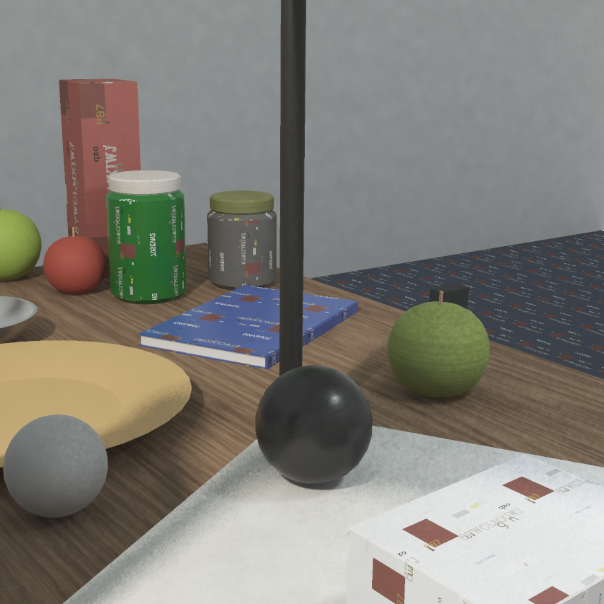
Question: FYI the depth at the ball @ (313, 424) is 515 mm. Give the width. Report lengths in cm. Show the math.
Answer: Distance from the camera = 51.5 cm (your figure)
Edge pixels: (272, 383), (355, 466)
Size in pixels = sqrt((355 - 272)^2 + (466 - 383)^2) = 117 px
Focal length: about 940 px
Real size = distance from the camera * size in pixels / focal length = 51.5 * 117 / 940 = 6.4 cm
